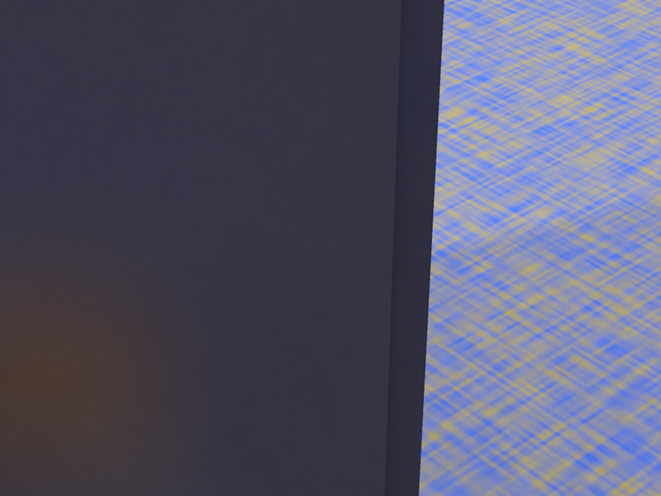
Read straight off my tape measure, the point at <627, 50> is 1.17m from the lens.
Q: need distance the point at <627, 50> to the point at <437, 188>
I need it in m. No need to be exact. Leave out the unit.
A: 0.26
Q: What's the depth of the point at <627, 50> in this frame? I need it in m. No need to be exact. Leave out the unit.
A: 1.17
